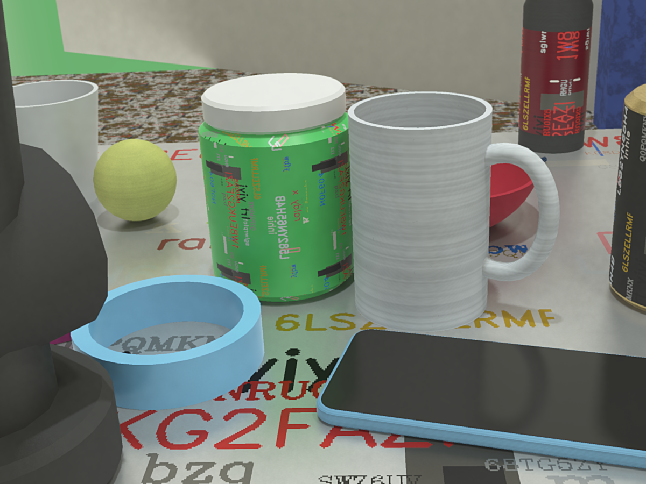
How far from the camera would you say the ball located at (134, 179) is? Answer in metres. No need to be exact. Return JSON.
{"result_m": 0.59}
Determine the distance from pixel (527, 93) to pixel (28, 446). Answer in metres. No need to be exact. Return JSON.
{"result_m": 0.51}
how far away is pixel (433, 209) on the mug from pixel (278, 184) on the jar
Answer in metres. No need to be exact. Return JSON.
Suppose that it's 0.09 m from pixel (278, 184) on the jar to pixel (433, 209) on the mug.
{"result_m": 0.09}
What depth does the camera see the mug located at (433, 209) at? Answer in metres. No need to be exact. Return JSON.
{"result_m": 0.46}
